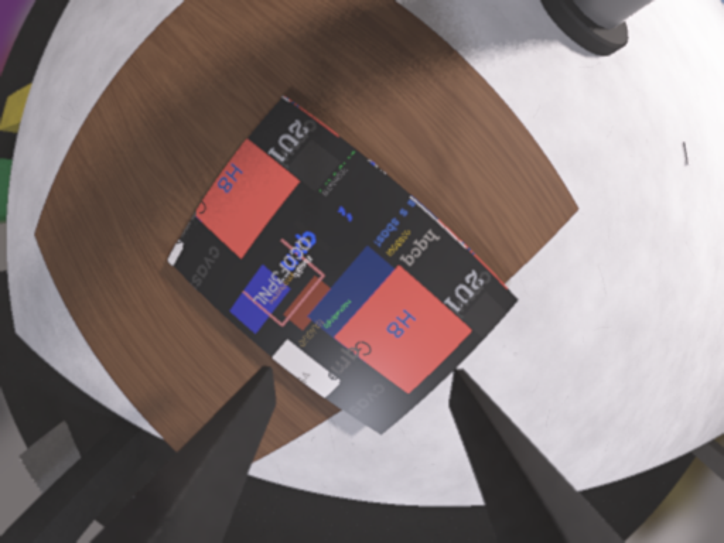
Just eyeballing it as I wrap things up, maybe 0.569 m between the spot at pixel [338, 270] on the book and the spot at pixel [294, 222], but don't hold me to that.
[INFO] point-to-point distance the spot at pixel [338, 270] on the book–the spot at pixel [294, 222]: 0.036 m
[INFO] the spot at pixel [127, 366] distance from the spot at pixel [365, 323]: 0.223 m
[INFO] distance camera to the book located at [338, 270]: 0.157 m
